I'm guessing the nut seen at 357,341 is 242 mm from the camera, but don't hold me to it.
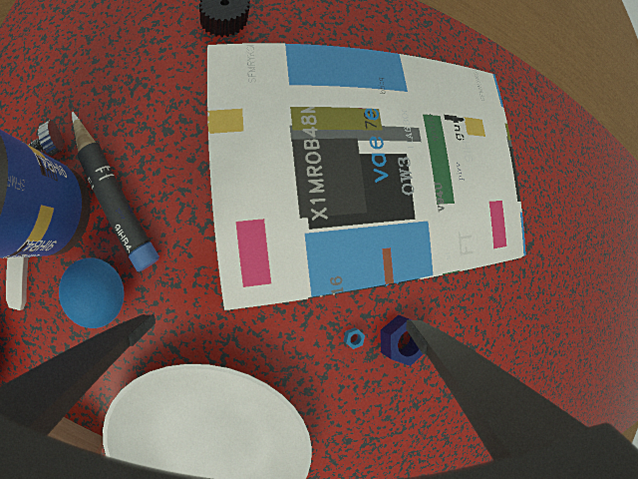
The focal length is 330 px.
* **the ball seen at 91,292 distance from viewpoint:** 146 mm.
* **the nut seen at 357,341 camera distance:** 227 mm.
